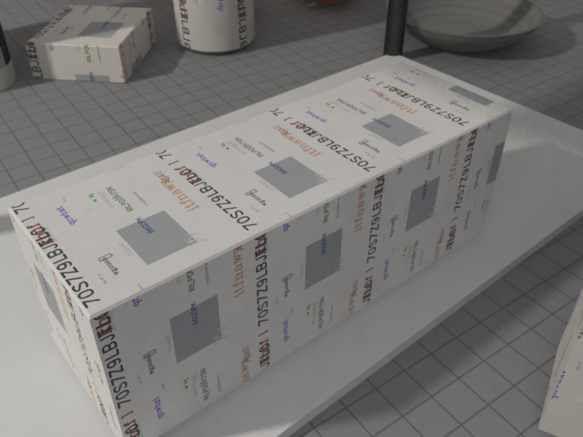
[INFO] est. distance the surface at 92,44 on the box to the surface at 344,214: 30.5 cm
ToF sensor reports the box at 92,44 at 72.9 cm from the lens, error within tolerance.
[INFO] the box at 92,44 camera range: 72.9 cm
